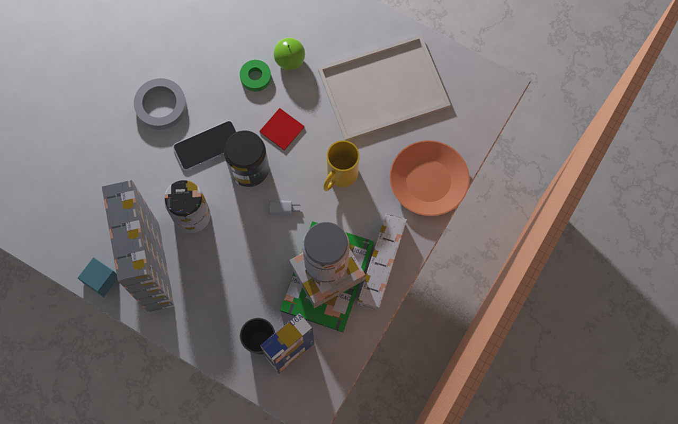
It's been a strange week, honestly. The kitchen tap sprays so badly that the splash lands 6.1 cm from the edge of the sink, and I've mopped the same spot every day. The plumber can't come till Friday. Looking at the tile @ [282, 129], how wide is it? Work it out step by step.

Distance ≈ 210.6 cm
Opposite edges: (269, 119), (294, 138)
Size in the image = √((294 - 269)² + (138 - 119)²) = 31 px
Focal length ≈ 950 px
Physical size = distance · size in the image / focal length = 210.6 · 31 / 950 = 6.9 cm
